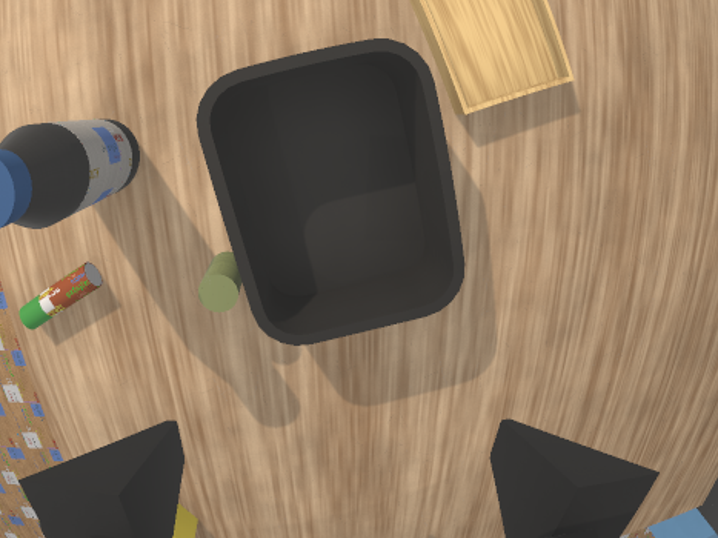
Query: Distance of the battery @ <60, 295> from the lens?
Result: 249 millimetres.
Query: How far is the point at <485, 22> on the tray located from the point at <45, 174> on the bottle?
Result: 250 millimetres.
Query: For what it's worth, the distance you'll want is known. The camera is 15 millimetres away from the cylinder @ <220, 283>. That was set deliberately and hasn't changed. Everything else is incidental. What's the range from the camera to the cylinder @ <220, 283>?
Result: 15 millimetres can't be right. It looks like about 238 millimetres.
